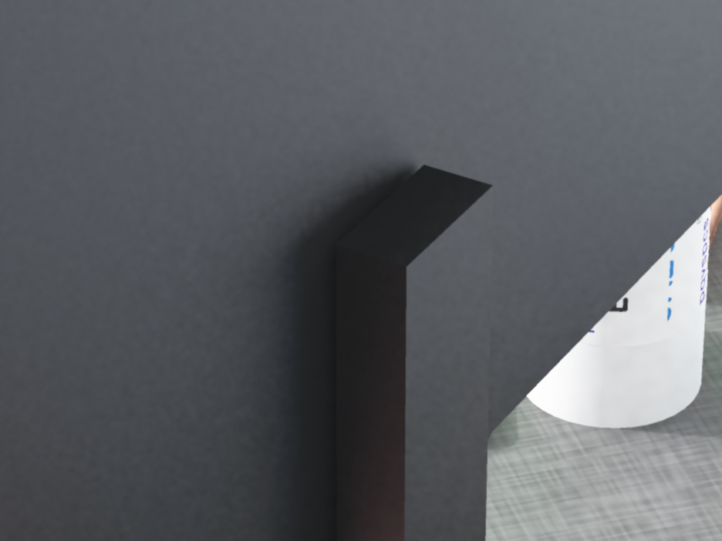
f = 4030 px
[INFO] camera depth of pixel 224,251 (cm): 117.7
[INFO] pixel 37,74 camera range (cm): 105.6
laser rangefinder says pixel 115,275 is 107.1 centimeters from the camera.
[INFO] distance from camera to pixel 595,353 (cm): 155
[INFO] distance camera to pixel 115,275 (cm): 107.1
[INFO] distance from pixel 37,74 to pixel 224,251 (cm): 13.1
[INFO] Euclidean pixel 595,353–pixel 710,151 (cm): 14.5
